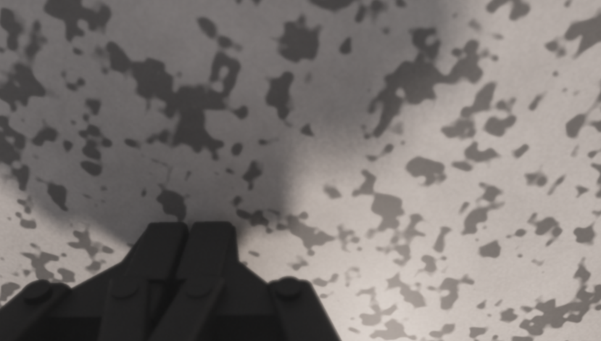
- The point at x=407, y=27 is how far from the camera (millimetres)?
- Somewhere near 82 millimeters.
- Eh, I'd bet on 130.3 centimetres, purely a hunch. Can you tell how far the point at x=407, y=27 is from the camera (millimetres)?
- I'd say 82 millimeters.
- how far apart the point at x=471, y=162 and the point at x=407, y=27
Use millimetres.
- approx 30 millimeters
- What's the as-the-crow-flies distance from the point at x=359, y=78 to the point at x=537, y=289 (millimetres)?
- I'd say 65 millimeters.
